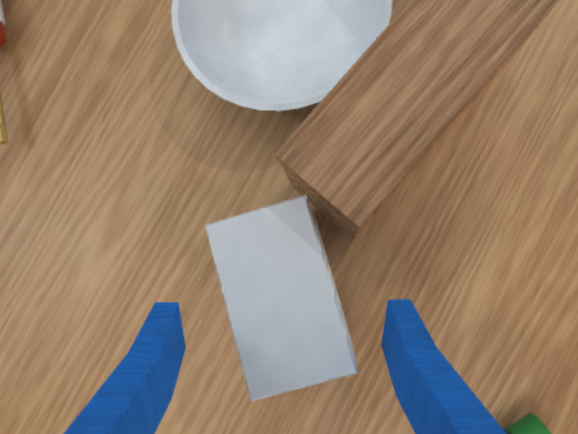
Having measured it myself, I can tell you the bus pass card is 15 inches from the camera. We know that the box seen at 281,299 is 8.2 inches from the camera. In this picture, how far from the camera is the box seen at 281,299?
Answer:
8.2 inches.
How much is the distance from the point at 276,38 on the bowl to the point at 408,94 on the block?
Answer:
It comes to 5.3 inches.
